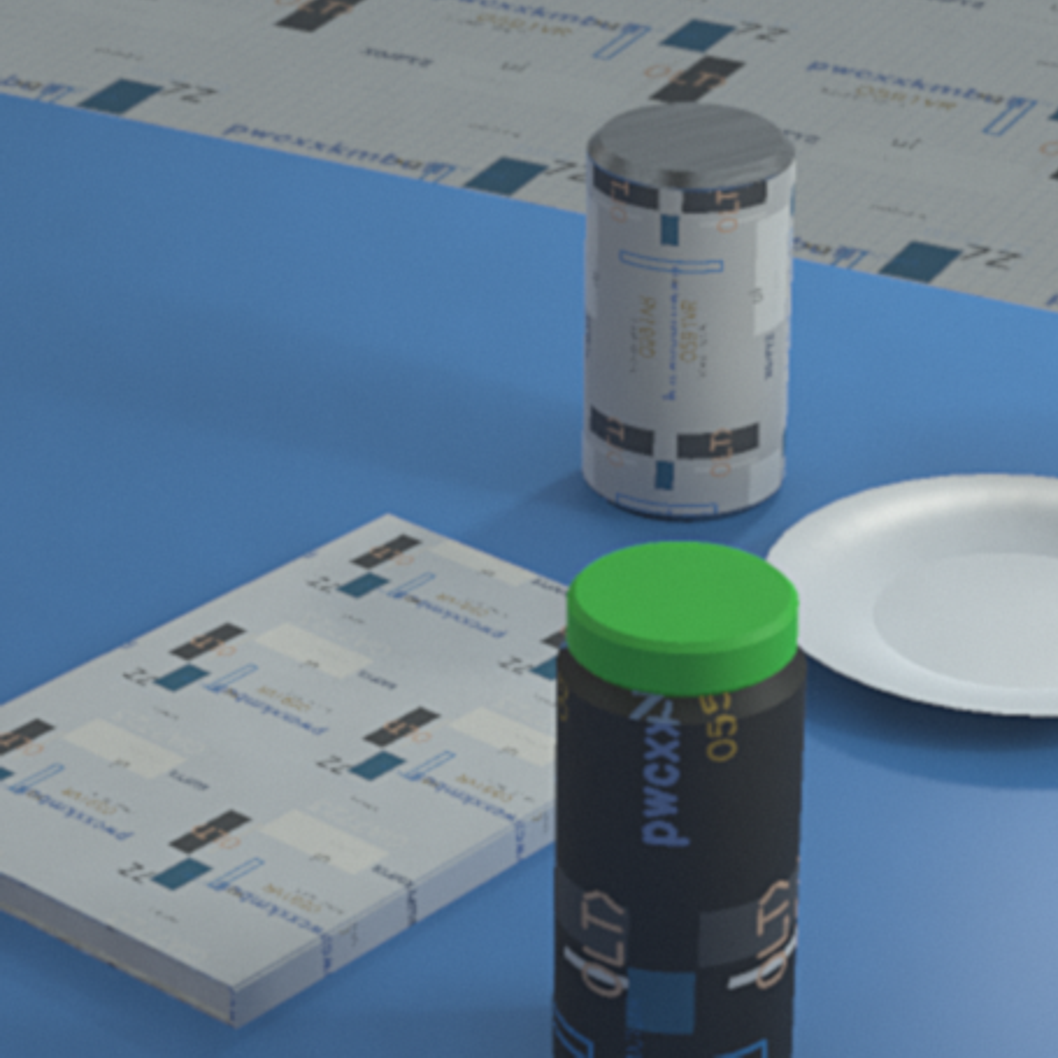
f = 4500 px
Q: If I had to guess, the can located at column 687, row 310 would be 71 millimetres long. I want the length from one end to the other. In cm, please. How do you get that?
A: Distance from the camera ~ 144.0 cm
Opposite edges: (684, 522), (691, 103)
Apparent size = sqrt((691 - 684)**2 + (522 - 103)**2) = 419 px
Actual size = distance from the camera * apparent size / focal length = 144.0 * 419 / 4500 = 13.4 cm
